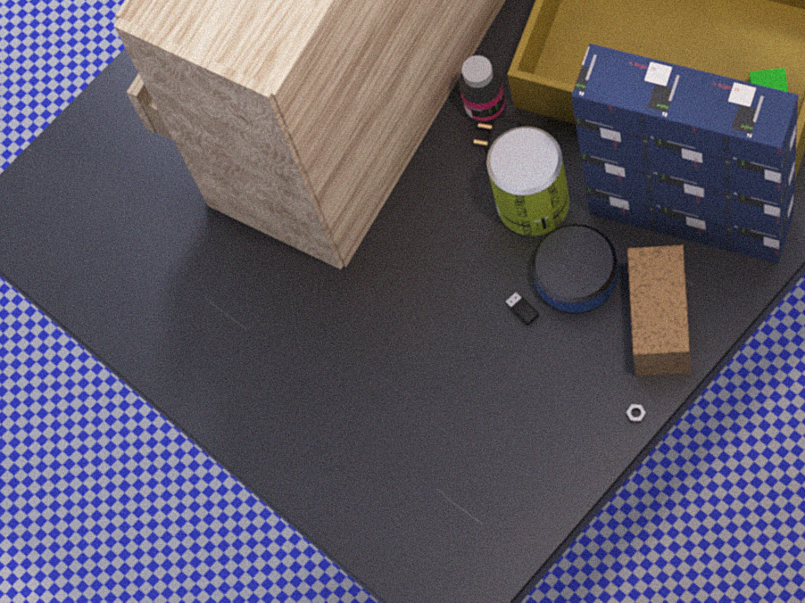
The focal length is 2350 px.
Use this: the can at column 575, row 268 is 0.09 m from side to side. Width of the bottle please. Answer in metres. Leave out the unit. 0.05
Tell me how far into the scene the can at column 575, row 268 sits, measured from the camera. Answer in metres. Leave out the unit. 2.47
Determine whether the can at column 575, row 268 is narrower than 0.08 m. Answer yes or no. No
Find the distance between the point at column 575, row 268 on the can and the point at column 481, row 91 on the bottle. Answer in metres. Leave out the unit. 0.22
